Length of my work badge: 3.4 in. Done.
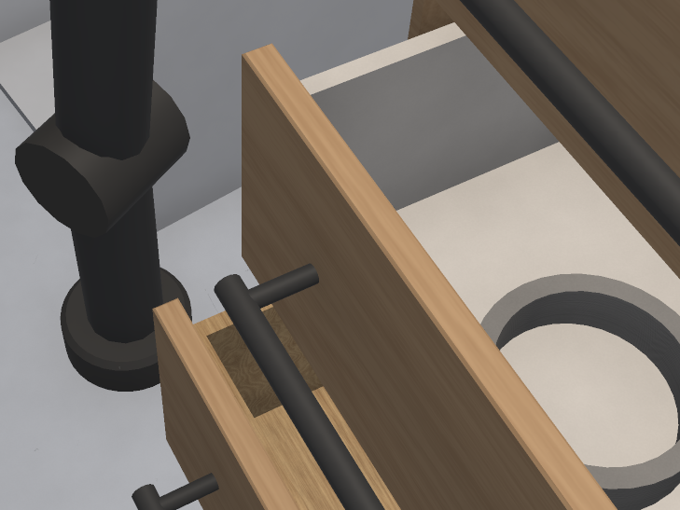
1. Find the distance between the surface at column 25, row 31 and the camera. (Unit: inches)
About 37.6 in
